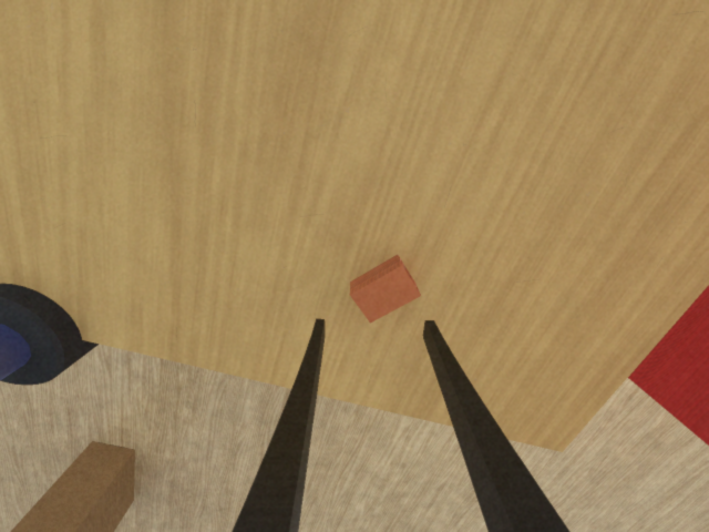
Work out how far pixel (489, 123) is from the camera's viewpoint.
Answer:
0.184 metres.
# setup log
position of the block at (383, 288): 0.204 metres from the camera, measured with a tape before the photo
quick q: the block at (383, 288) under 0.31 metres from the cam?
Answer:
Yes.
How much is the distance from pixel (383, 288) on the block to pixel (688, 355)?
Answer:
0.602 metres.
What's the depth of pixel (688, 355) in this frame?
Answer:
0.466 metres.
